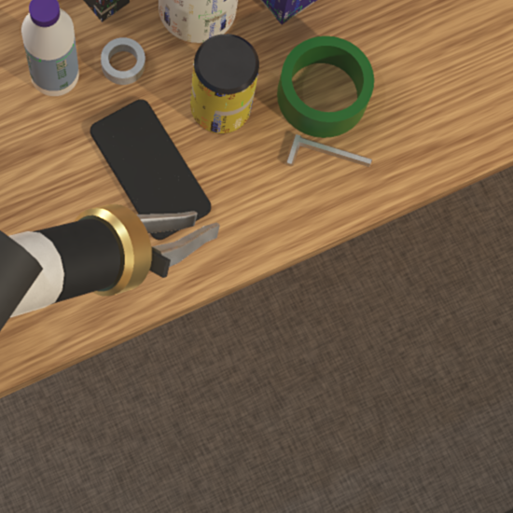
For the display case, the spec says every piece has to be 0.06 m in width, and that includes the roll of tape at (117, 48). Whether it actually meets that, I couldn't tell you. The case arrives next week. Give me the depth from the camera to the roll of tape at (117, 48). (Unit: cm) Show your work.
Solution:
Real span ≈ 4.6 cm
Edge pixels: (101, 61), (144, 61)
Span in the image = 144 − 101 = 43 px
Focal length ≈ 1390 px
Distance from the camera = focal length × real span / span in the image = 1390 × 4.6 / 43 = 148.7 cm
